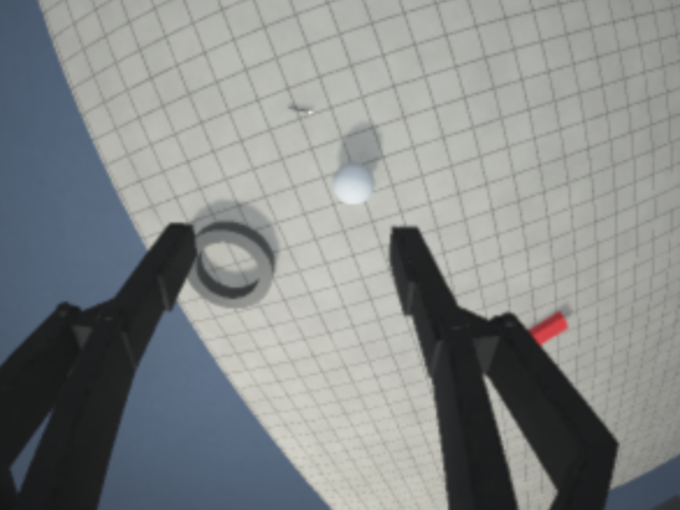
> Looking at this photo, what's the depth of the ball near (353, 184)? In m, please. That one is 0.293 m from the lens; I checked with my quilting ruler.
0.293
